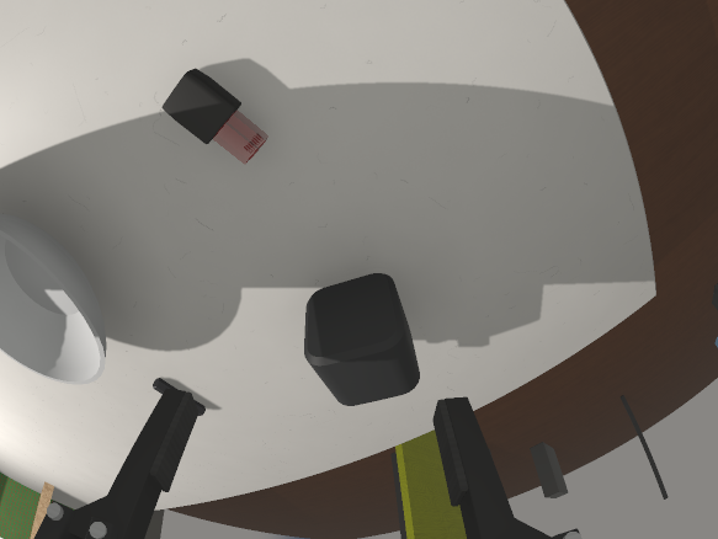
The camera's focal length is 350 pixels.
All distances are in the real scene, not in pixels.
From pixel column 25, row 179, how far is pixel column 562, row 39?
24 centimeters
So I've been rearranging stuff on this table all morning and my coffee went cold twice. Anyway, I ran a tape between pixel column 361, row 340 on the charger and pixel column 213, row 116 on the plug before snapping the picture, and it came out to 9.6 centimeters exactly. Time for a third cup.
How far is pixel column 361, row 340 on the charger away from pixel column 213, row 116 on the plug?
I'll go with the given 9.6 centimeters.
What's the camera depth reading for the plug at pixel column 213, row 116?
Depth: 9.9 centimeters.
